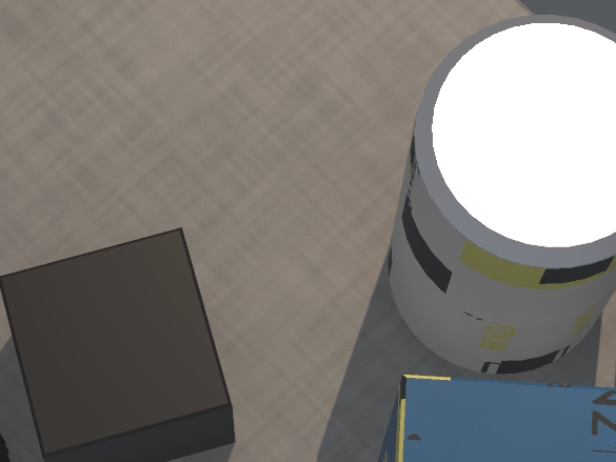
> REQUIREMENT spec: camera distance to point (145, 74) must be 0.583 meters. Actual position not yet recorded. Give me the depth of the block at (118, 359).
Looks like 0.537 meters.
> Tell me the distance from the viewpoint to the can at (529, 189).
It's about 0.48 meters away.
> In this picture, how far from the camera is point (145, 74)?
About 0.618 meters.
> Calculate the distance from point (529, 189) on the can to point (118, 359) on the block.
I get 0.127 meters.
